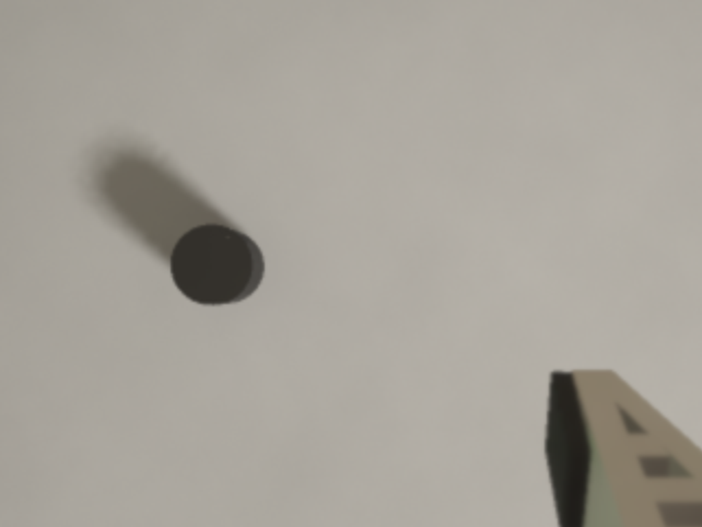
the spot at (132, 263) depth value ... 27.5 cm
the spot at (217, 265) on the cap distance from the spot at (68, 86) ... 7.3 cm
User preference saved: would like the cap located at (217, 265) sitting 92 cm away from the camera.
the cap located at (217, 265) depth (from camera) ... 24.9 cm
